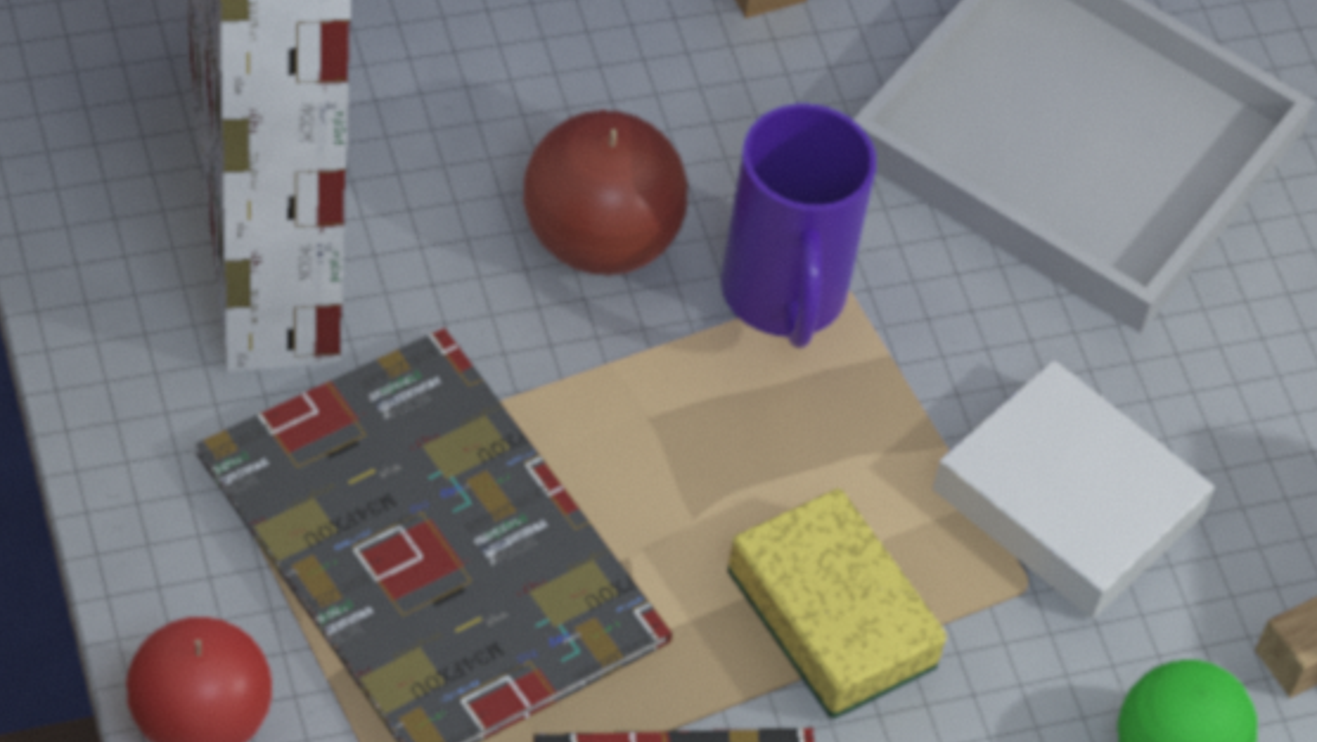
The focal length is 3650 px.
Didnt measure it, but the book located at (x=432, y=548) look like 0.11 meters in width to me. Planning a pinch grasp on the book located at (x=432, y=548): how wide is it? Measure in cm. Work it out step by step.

Distance from the camera ≈ 174.2 cm
Edge pixels: (315, 625), (546, 463)
Span in pixels = √((546 - 315)² + (625 - 463)²) = 282 px
Physical span = distance from the camera × span in pixels / focal length = 174.2 × 282 / 3650 = 13.5 cm
